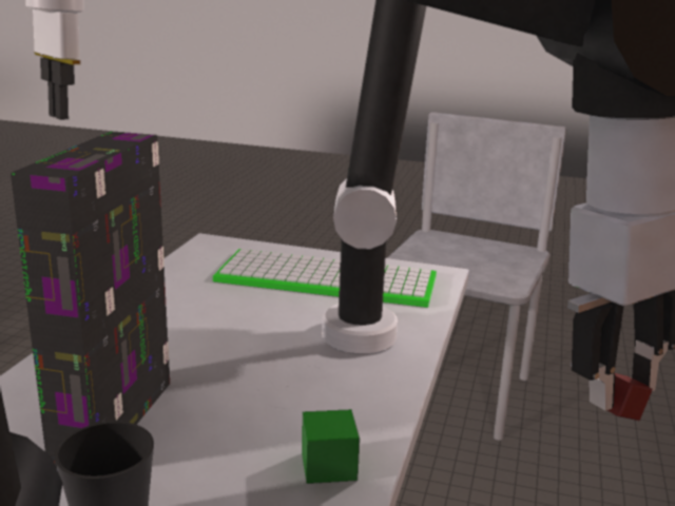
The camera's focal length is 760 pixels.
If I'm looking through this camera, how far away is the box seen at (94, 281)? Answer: 0.744 m
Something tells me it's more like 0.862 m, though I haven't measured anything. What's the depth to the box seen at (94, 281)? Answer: 0.744 m
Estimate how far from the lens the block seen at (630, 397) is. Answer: 0.54 m
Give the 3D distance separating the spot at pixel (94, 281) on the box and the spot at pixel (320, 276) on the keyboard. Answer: 0.556 m
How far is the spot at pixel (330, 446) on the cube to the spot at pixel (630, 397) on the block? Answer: 0.331 m
